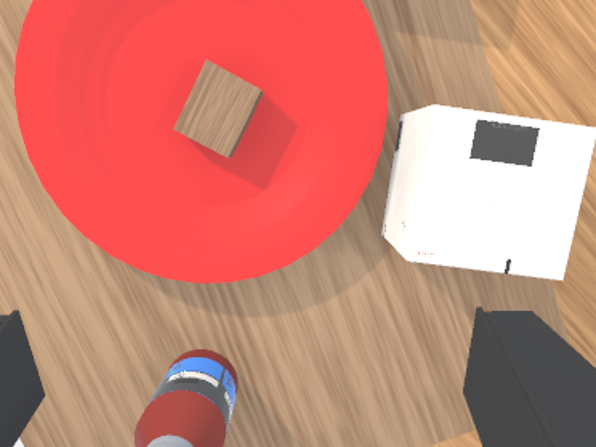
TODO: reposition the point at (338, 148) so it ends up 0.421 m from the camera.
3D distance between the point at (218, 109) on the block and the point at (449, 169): 0.146 m
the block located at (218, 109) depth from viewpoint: 0.333 m
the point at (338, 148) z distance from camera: 0.346 m
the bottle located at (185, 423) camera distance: 0.292 m
